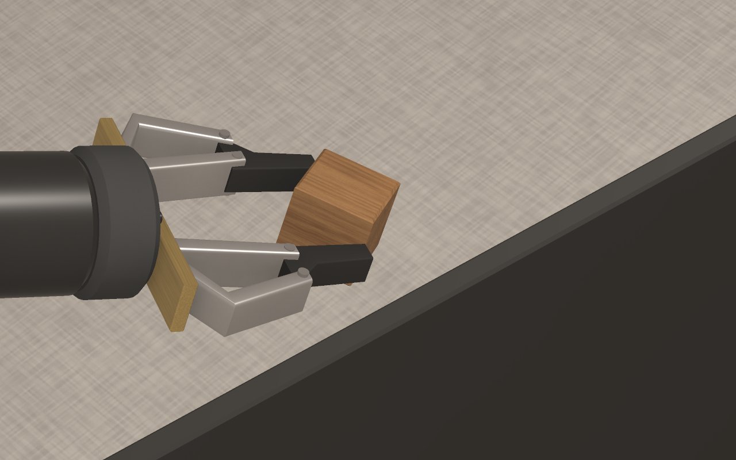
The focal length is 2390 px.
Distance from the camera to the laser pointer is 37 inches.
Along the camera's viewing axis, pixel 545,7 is 57 inches out.
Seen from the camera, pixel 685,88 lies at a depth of 55 inches.
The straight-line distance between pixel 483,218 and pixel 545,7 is 7 inches.
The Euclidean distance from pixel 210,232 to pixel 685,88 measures 12 inches.
